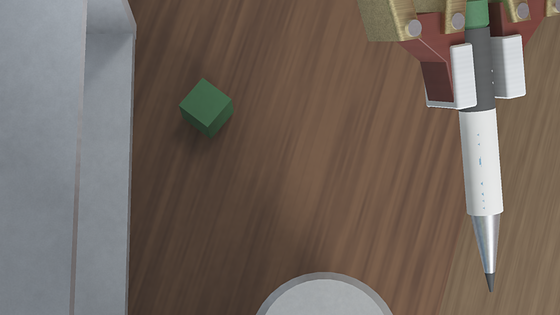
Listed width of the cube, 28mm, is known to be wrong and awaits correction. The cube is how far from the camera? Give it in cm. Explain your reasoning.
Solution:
Real span ≈ 2.7 cm
Opposite edges: (188, 94), (225, 122)
Span in pixels = √((225 - 188)² + (122 - 94)²) = 46 px
Focal length ≈ 1070 px
Depth = focal length · real span / span in pixels = 1070 · 2.7 / 46 = 62.8 cm
